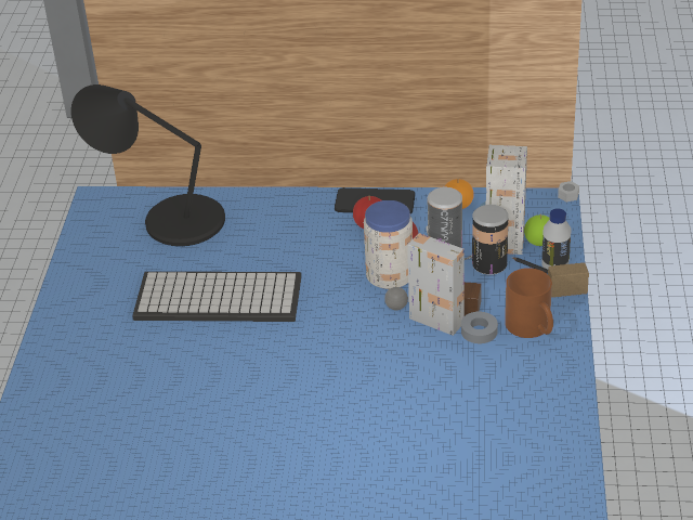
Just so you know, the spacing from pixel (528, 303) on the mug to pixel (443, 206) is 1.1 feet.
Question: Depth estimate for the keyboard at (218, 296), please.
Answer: About 10.7 feet.

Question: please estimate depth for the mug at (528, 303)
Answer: About 10.1 feet.

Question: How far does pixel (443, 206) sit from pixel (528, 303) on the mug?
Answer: 1.1 feet.

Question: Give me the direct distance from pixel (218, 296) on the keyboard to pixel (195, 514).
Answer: About 2 feet.

